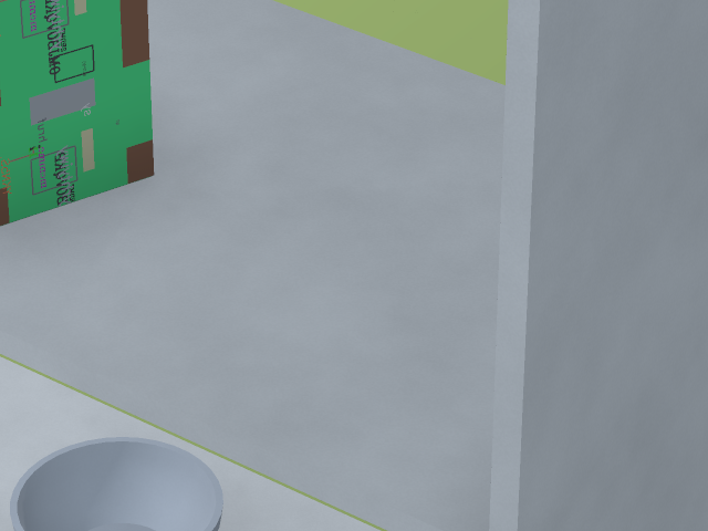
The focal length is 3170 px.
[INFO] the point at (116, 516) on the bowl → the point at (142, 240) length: 27 cm
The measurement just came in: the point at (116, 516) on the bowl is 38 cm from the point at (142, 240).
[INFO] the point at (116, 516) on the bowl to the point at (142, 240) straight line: 38 cm
